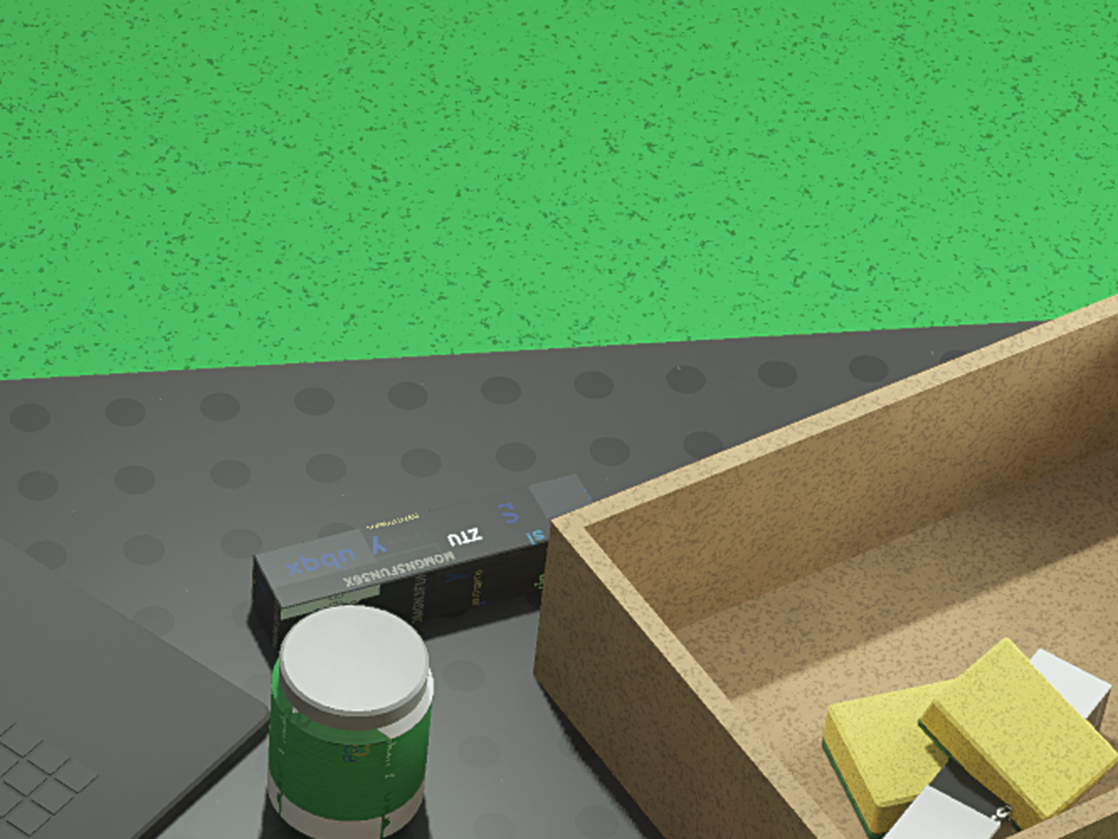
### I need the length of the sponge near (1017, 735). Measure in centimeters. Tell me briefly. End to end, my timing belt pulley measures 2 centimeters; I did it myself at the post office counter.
Around 9 centimeters long.

